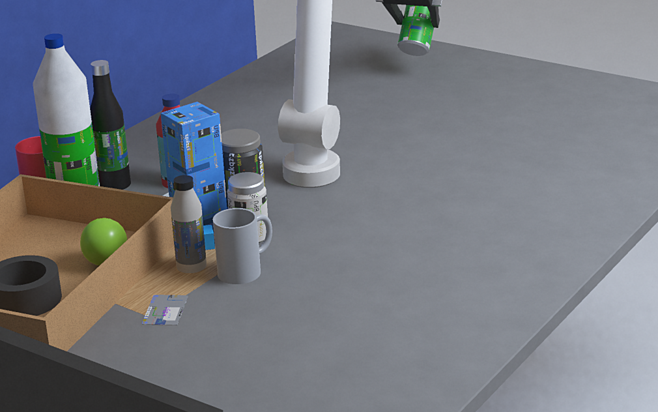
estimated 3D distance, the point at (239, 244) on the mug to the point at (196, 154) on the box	0.19 m
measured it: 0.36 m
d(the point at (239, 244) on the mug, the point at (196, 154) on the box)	0.36 m
